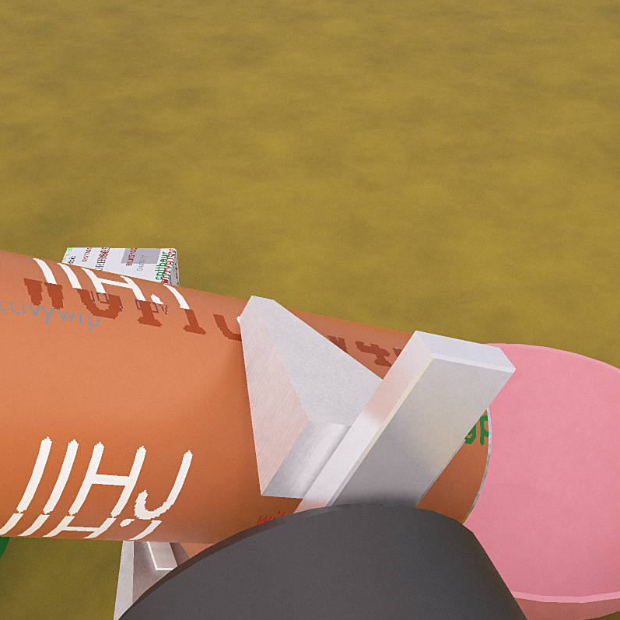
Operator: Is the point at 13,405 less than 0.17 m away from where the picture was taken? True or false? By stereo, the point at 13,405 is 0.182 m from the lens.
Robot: False
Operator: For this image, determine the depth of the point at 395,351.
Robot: 0.248 m
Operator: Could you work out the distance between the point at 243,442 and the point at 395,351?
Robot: 0.055 m
